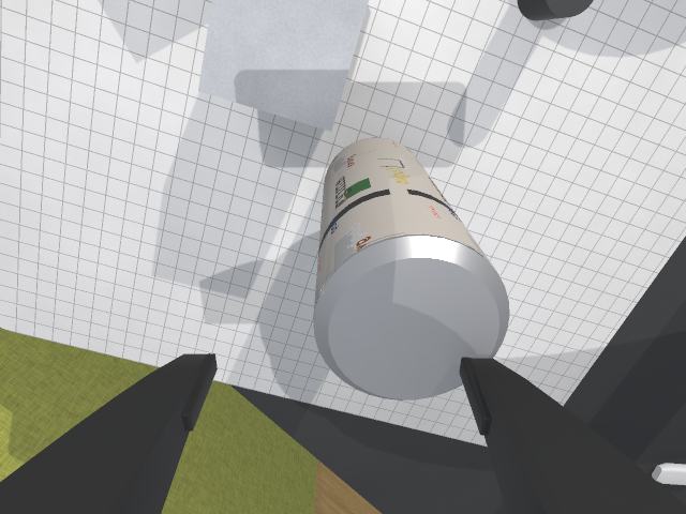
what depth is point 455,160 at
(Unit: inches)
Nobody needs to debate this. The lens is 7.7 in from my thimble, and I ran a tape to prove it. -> Approx. 9.2 in
